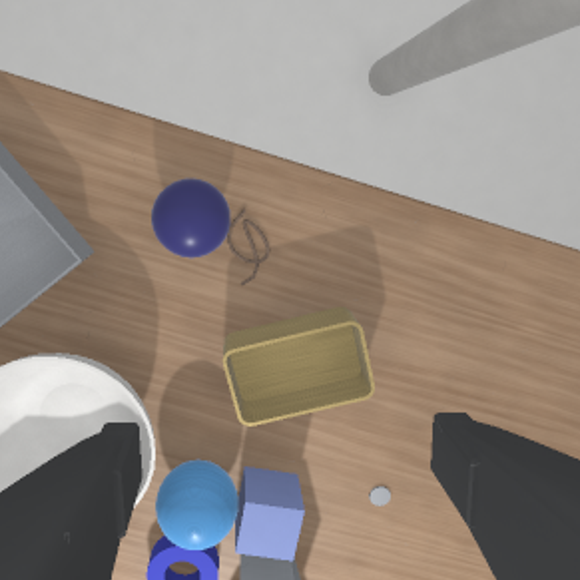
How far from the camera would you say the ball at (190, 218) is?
13.2 in.
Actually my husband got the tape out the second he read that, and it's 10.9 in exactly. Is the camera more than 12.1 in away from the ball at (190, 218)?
No.
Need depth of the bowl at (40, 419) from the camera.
13.6 in.
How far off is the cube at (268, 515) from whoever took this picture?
13.4 in.
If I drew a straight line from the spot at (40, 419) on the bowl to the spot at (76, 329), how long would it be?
2.8 in.
